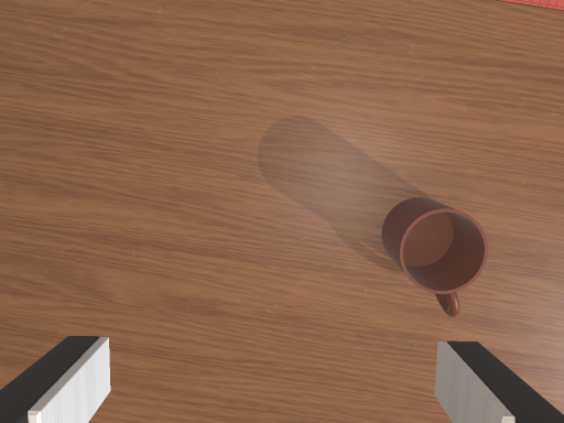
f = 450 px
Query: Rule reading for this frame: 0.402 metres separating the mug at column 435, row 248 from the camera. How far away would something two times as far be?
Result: 0.804 metres.
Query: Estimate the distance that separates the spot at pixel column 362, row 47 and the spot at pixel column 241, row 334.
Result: 0.277 metres.
